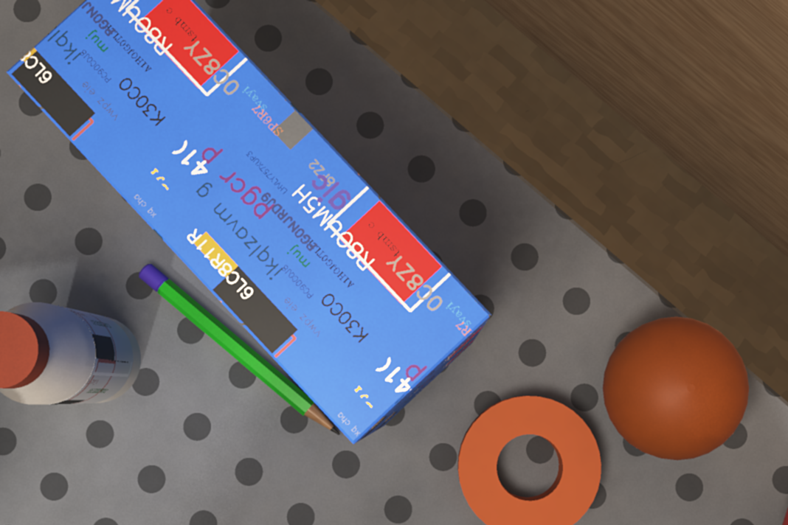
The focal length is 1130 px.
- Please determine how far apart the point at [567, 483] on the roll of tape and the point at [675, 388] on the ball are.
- Roughly 7.8 centimeters.
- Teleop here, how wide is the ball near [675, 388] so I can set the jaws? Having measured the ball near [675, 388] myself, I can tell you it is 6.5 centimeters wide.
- 6.5 centimeters.
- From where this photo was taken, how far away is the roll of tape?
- Roughly 54.6 centimeters.
